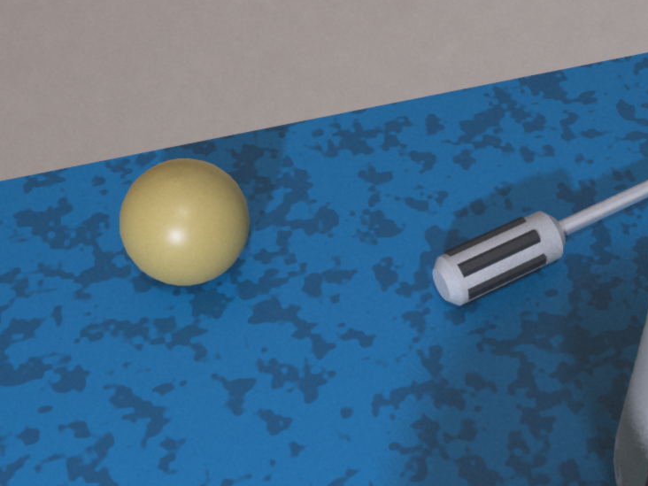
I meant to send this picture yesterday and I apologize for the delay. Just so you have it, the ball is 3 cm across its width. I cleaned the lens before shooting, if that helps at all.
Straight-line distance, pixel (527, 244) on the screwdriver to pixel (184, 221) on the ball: 8 cm.
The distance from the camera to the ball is 26 cm.
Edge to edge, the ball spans 3 cm.
